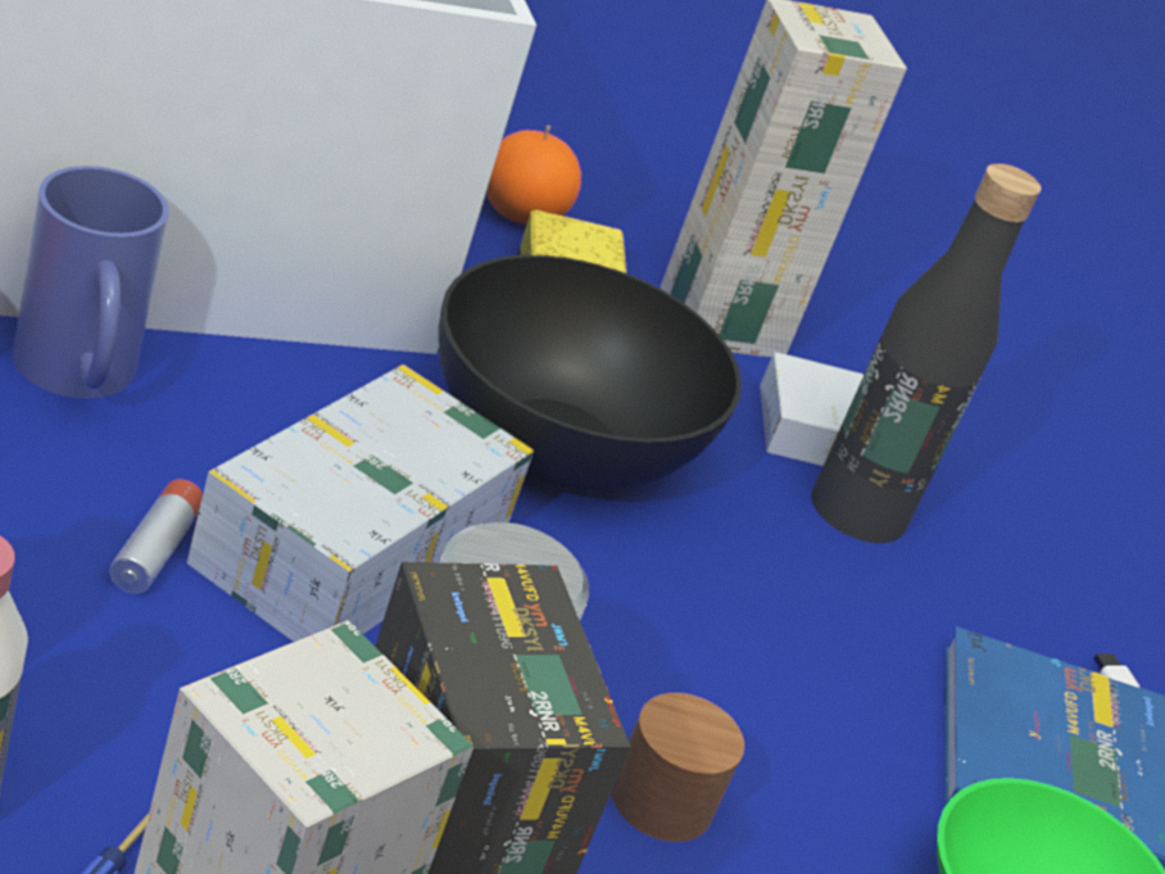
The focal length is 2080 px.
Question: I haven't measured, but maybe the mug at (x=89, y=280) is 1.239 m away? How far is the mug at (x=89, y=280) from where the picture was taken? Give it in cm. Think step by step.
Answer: True size ≈ 6.5 cm
Edge pixels: (25, 269), (151, 294)
Apparent size = √((151 - 25)² + (294 - 269)²) = 128 px
Depth = focal length · true size / apparent size = 2080 · 6.5 / 128 = 105.6 cm
